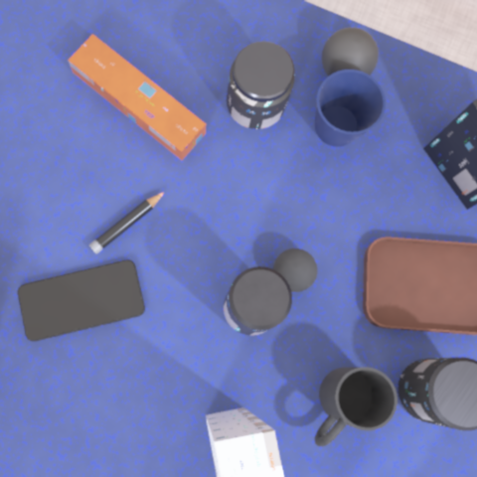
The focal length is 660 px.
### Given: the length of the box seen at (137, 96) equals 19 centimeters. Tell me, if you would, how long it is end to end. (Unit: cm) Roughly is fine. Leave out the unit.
19

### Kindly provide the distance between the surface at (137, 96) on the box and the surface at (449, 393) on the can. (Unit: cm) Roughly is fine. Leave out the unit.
49

